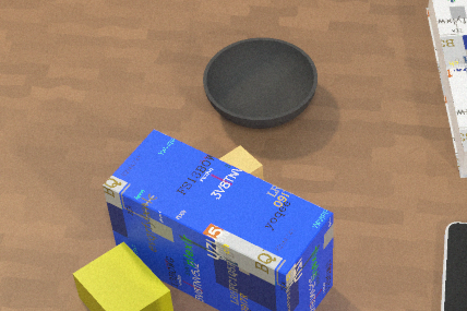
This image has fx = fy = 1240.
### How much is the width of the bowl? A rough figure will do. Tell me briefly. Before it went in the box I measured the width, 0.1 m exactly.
The stated value is 0.1 m.

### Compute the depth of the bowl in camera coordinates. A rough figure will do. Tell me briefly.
That's 1.12 m.

